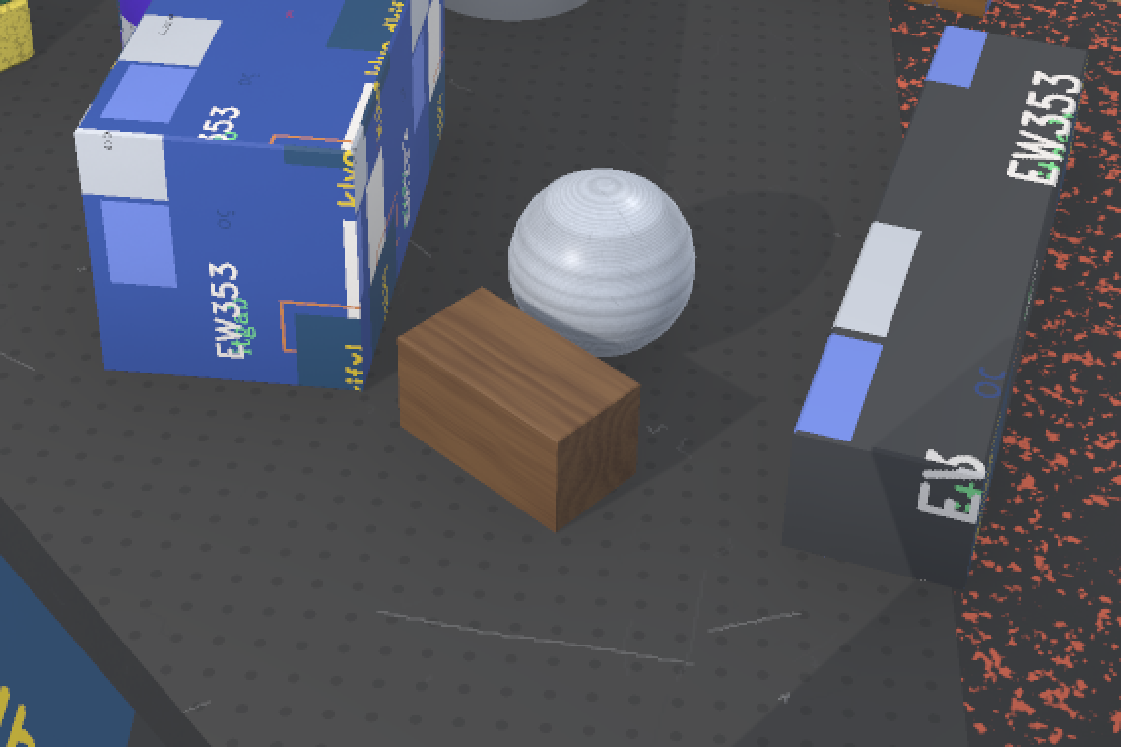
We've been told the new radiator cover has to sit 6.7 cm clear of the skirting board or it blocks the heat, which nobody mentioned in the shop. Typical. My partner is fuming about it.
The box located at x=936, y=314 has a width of 4.3 cm.
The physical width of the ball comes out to 4.7 cm.
